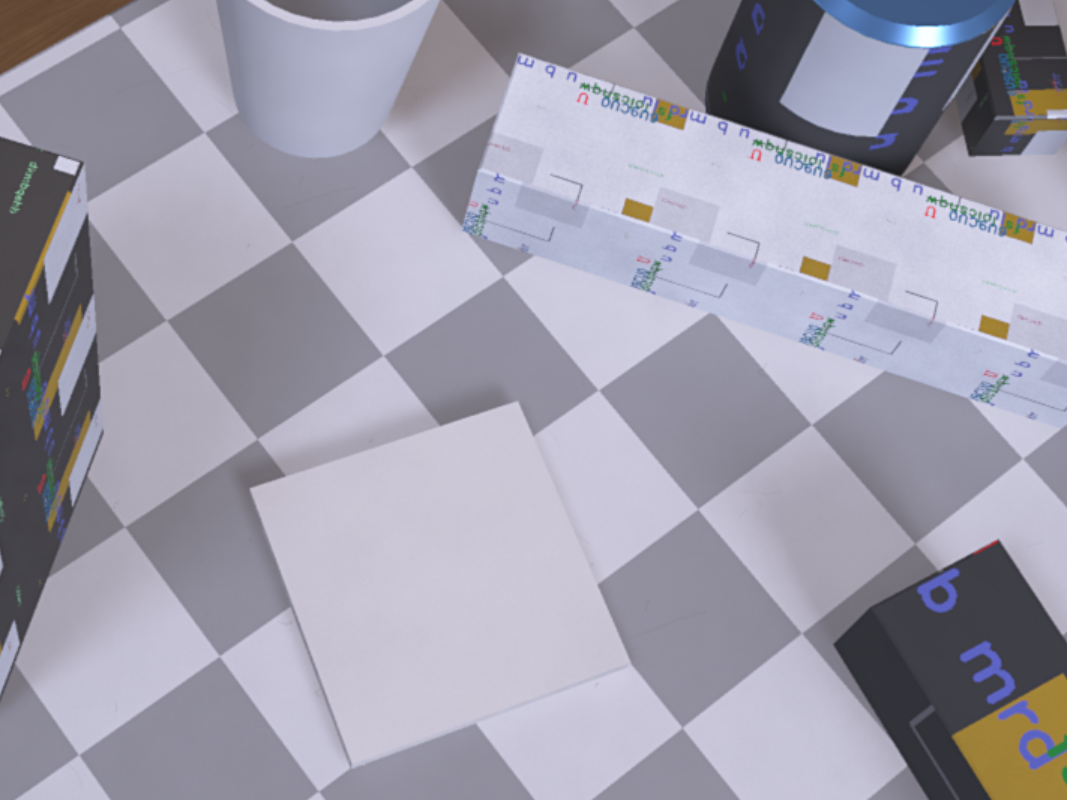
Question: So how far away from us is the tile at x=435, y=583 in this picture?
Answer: approx. 0.631 m

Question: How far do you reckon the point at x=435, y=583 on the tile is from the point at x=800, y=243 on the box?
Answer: approx. 0.153 m

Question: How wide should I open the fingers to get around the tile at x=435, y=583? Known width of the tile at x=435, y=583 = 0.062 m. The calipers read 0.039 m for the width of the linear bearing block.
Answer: 0.062 m

